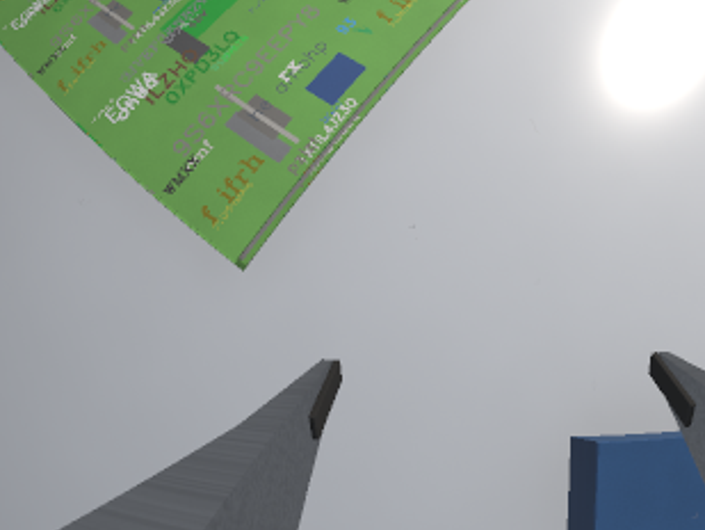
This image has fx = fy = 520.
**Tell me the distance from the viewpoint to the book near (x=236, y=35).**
About 7.1 in.

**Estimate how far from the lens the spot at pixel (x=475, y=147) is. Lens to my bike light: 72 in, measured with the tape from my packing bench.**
About 6.7 in.

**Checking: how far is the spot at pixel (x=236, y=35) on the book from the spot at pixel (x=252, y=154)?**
About 2 in.

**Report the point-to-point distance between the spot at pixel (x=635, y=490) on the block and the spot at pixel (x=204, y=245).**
About 5.9 in.

